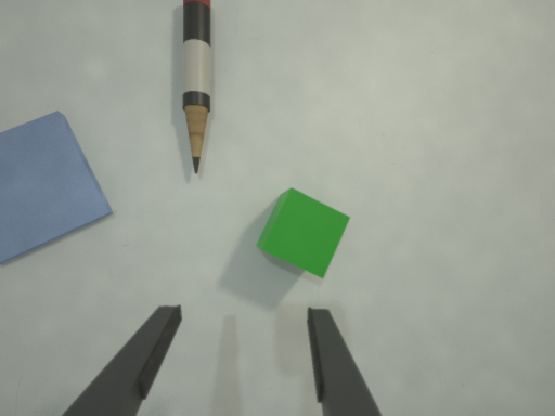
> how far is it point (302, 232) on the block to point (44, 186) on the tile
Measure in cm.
14.1 centimetres
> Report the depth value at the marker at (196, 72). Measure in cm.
17.4 centimetres
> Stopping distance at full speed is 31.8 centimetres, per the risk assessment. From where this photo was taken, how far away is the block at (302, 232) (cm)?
15.9 centimetres
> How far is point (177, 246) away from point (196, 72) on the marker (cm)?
10.1 centimetres
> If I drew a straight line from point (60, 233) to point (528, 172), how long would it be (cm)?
30.7 centimetres
